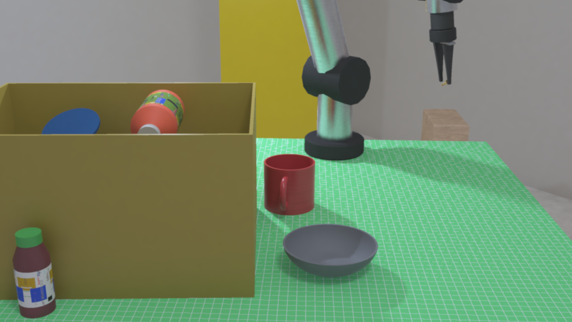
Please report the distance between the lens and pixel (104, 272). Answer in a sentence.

Measured from the camera, pixel (104, 272) is 83.5 centimetres away.

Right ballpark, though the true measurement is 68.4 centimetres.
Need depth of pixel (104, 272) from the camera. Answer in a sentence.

The distance from the camera to pixel (104, 272) is 68.4 centimetres.

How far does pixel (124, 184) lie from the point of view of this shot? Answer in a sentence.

The range from the camera to pixel (124, 184) is 65.4 centimetres.

